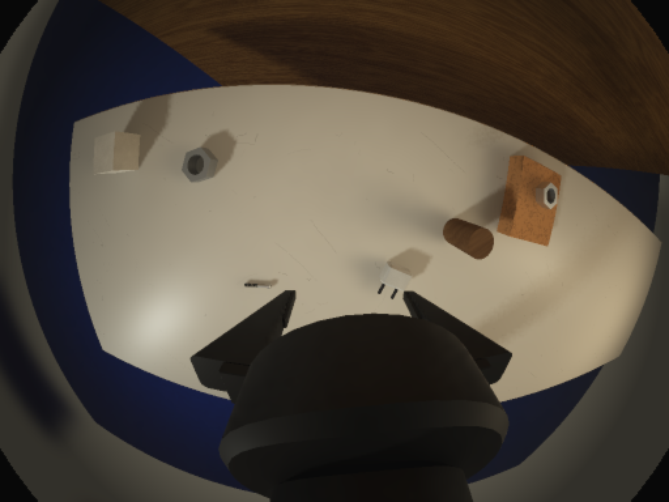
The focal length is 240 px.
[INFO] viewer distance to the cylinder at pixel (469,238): 22.2 cm
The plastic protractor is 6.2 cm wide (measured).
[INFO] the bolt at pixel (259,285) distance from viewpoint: 29.9 cm
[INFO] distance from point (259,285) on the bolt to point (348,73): 77.1 cm
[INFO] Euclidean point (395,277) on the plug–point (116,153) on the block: 39.9 cm
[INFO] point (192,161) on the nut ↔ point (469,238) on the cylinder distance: 33.1 cm
